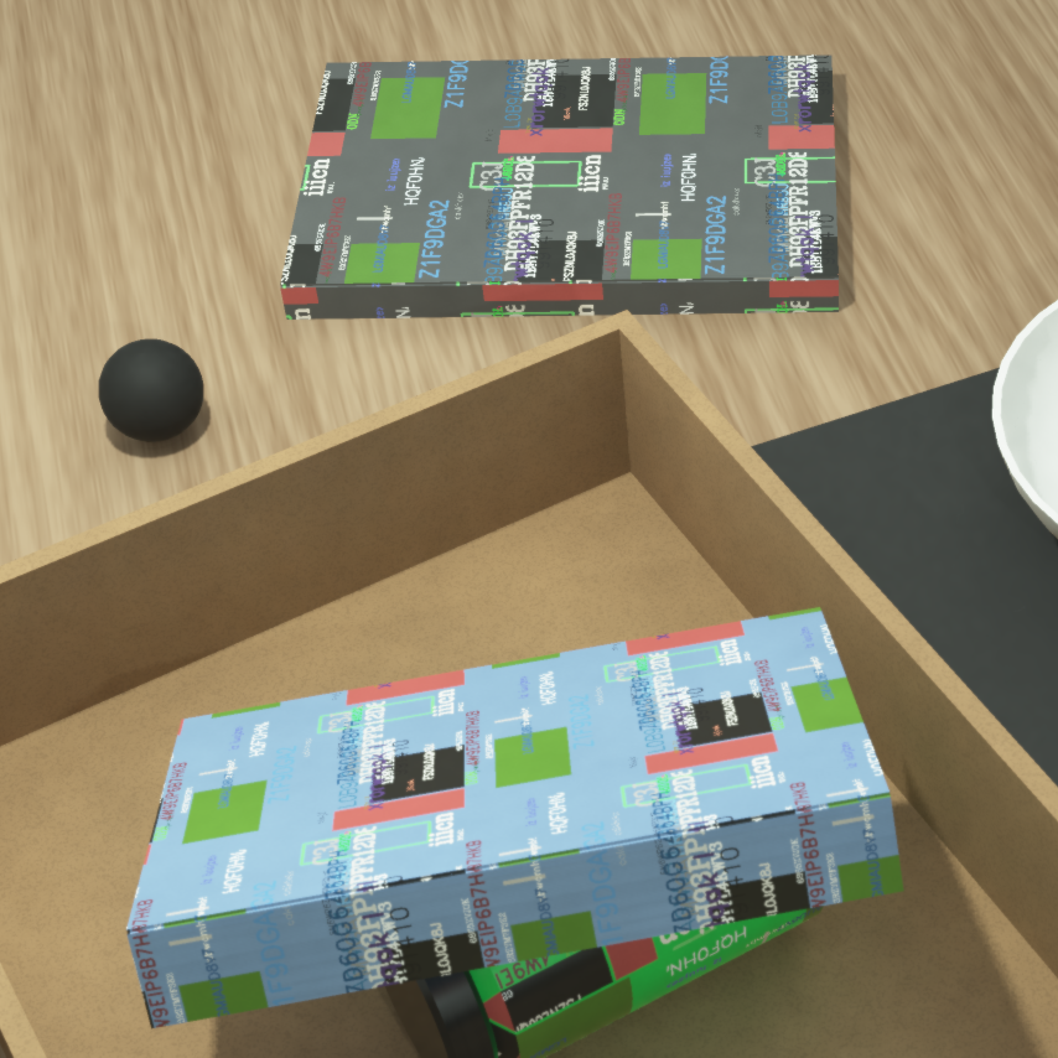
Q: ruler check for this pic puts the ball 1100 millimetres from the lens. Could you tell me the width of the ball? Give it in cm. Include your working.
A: Depth ≈ 110.0 cm (given)
Opposite edges: (114, 353), (188, 427)
Size in the image = √((188 - 114)² + (427 - 353)²) = 105 px
Focal length ≈ 2520 px
True size = depth · size in the image / focal length = 110.0 · 105 / 2520 = 4.6 cm
